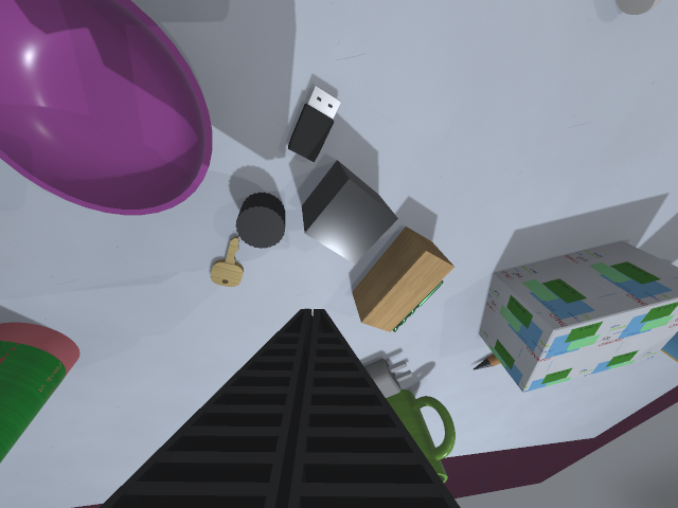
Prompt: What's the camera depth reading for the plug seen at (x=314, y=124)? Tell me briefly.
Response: Around 12.8 cm.

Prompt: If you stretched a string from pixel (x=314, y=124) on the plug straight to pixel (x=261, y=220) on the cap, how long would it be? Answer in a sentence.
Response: The distance is about 5.6 cm.

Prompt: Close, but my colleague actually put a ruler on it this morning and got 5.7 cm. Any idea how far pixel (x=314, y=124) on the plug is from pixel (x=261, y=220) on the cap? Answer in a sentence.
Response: The answer is 5.7 cm.

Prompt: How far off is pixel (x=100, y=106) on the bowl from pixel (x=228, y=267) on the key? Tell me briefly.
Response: Straight line: 10 cm.

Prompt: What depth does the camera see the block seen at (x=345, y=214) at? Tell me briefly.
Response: 13 cm from the camera.

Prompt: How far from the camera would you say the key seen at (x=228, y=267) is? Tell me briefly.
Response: Depth: 17.3 cm.

